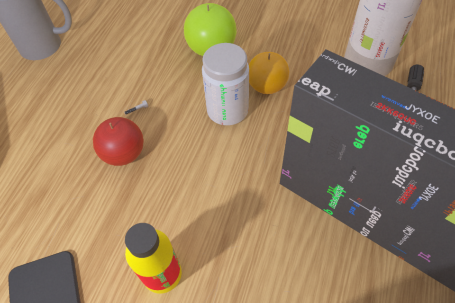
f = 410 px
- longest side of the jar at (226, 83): 114 millimetres
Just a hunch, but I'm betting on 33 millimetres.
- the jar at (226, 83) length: 114 millimetres
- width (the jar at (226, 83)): 57 millimetres
